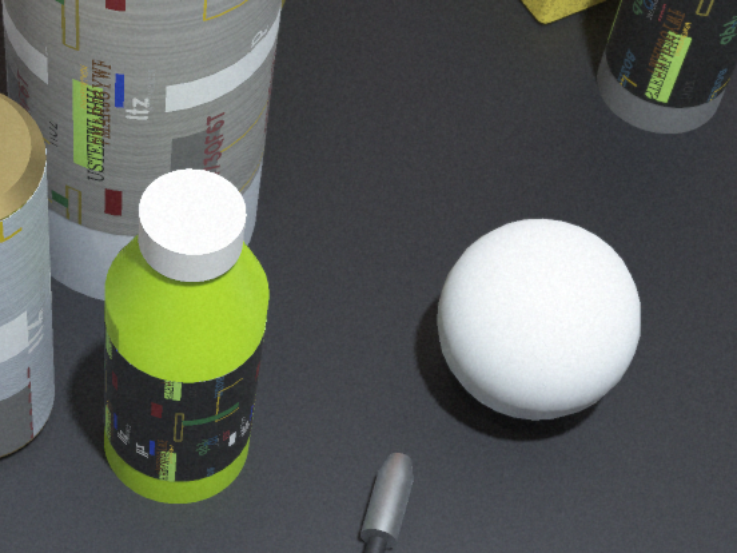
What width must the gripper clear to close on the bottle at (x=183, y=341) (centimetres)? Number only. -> 4.7
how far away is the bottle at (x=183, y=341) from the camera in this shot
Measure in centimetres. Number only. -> 54
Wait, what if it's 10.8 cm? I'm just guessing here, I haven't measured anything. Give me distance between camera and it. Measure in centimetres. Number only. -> 54
